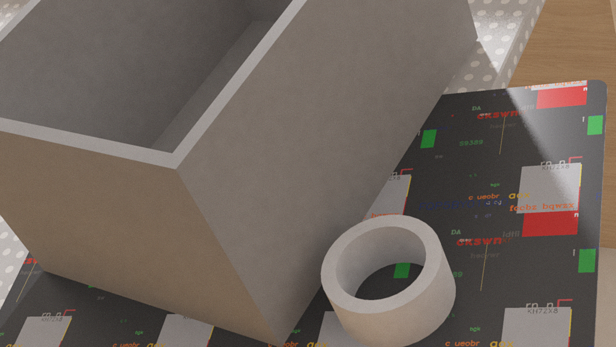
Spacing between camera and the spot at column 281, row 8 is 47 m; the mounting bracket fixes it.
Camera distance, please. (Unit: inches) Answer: 47 m can't be right. It looks like about 47.4 inches.
